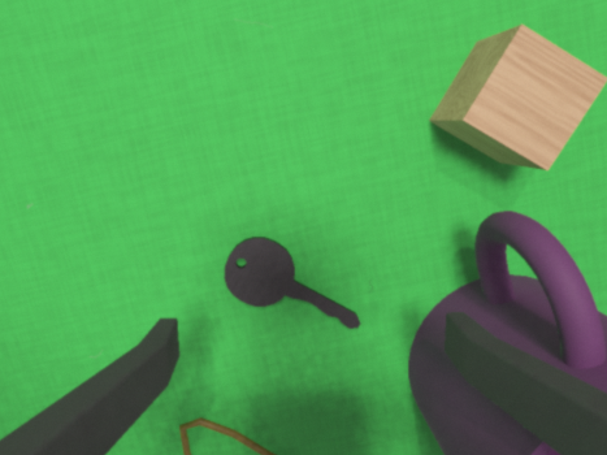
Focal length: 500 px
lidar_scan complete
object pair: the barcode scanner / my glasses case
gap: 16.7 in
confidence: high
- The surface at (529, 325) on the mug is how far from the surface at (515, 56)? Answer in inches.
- 3.2 in
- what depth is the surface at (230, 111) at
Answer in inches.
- 7.1 in
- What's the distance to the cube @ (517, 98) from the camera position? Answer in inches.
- 6.1 in
